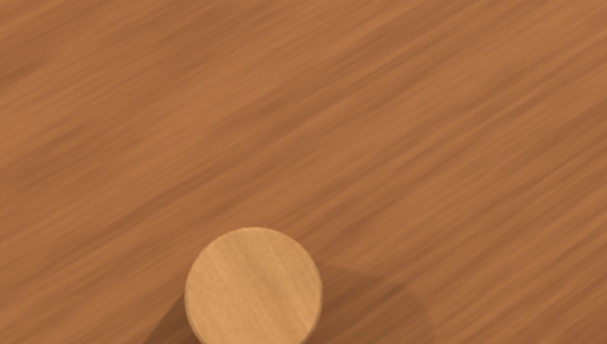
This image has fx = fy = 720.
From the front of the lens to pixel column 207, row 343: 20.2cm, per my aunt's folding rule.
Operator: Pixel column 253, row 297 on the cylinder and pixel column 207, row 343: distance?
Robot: The Euclidean distance from pixel column 253, row 297 on the cylinder to pixel column 207, row 343 measures 1.8cm.
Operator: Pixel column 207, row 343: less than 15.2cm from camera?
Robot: No
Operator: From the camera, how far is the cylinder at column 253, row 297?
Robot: The depth of the cylinder at column 253, row 297 is 20.6cm.
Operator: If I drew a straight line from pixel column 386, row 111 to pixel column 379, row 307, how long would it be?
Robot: The segment joining pixel column 386, row 111 and pixel column 379, row 307 has a length of 7.5cm.
